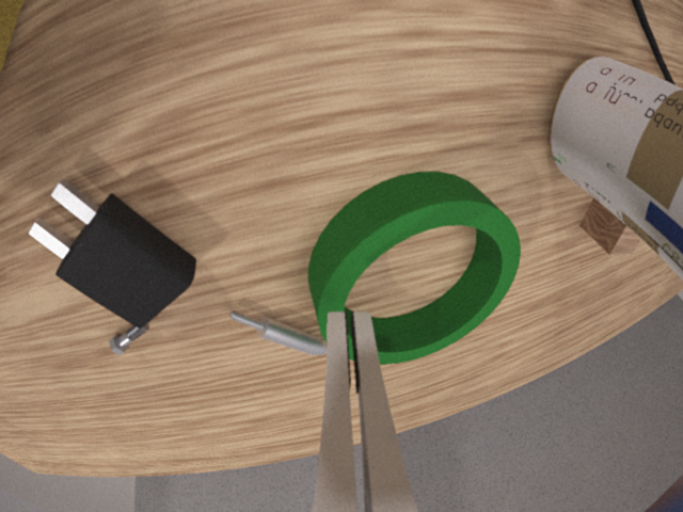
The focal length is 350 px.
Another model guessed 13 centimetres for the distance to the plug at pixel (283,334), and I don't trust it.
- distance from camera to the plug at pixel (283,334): 16.1 centimetres.
